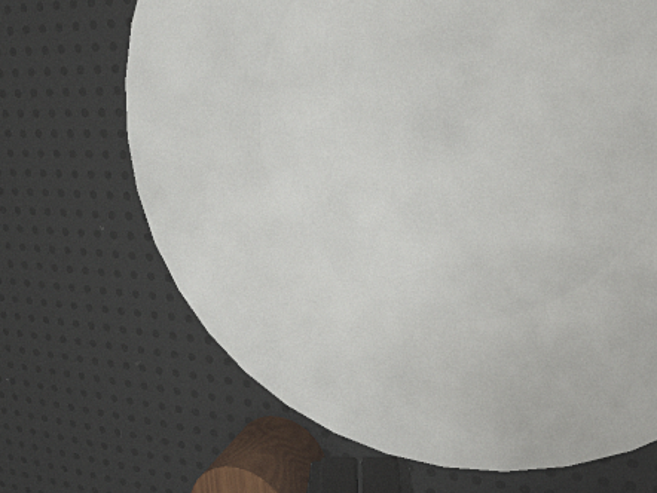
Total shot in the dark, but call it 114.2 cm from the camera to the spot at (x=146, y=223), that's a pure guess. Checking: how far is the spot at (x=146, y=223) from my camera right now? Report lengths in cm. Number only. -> 26.1
